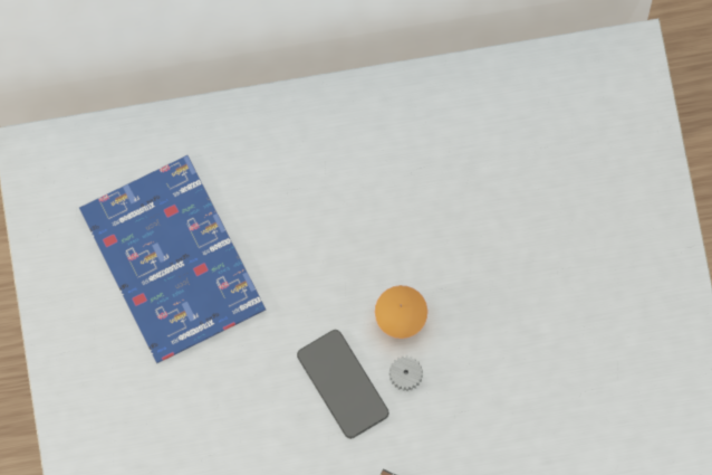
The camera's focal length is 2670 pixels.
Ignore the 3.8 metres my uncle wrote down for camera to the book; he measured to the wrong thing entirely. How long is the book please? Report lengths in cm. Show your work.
Depth: about 369.7 cm
Edges: (134, 181), (211, 337)
Size in pixels = sqrt((211 - 134)^2 + (337 - 181)^2) = 174 px
True size = depth * size in pixels / focal length = 369.7 * 174 / 2670 = 24.1 cm
